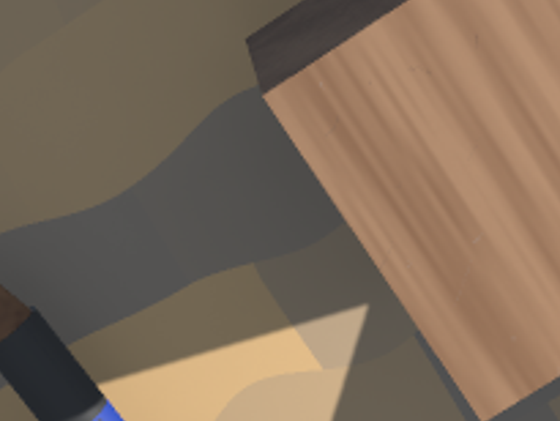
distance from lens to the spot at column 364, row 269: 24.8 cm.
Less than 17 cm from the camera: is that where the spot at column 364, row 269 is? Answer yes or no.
no

